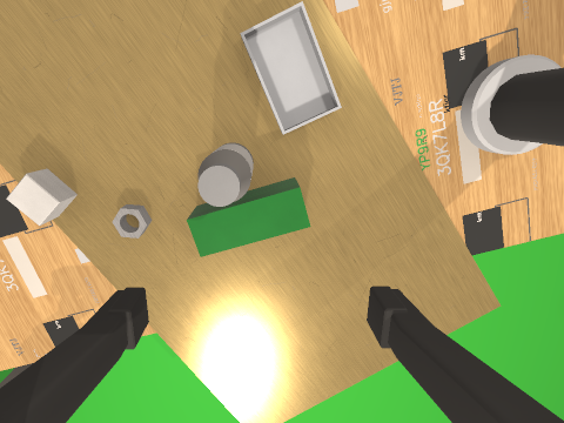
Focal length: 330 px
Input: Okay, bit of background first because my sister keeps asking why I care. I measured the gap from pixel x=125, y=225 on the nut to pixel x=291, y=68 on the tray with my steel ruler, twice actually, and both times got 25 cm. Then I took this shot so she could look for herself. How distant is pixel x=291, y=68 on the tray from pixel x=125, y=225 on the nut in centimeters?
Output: 25 cm
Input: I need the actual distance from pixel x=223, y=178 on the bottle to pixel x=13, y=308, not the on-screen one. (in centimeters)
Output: Straight line: 36.9 cm.
